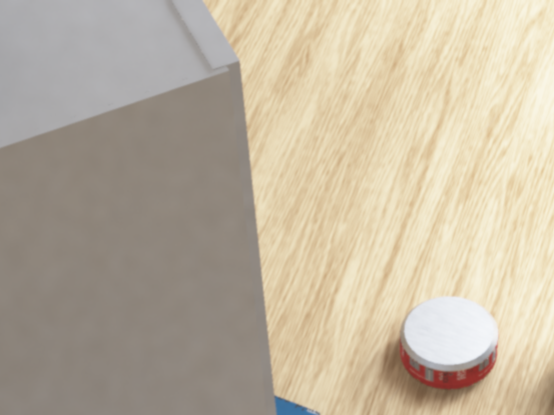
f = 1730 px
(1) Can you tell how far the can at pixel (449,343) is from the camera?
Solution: 1.52 meters.
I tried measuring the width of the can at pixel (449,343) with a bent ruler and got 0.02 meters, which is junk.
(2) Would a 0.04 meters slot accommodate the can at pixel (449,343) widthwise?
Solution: No.
